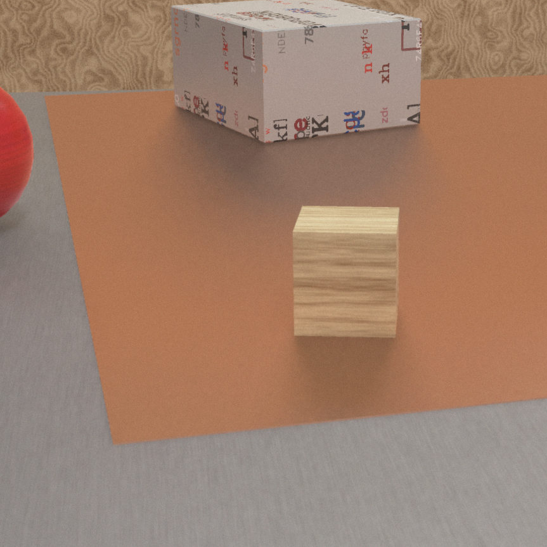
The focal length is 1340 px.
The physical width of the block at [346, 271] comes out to 3.1 cm.
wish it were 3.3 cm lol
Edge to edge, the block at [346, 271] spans 3.1 cm.
